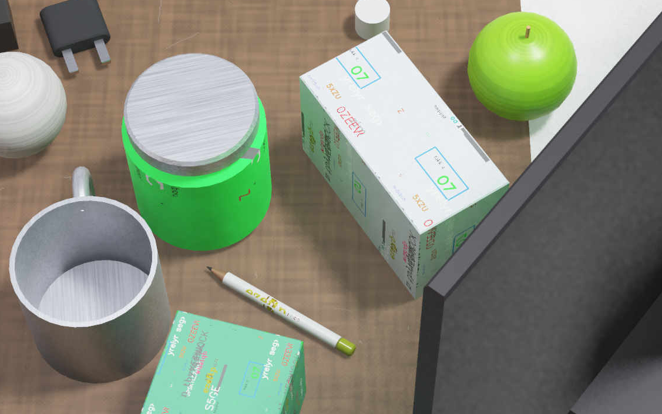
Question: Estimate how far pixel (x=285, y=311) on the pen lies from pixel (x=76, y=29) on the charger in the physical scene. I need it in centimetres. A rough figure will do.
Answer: approx. 25 cm

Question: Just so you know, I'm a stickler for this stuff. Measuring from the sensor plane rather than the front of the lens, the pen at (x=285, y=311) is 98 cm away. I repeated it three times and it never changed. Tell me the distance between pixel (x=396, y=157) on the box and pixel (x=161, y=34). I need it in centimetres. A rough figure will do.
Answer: approx. 23 cm

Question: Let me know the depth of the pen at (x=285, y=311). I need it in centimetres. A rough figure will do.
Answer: 98 cm

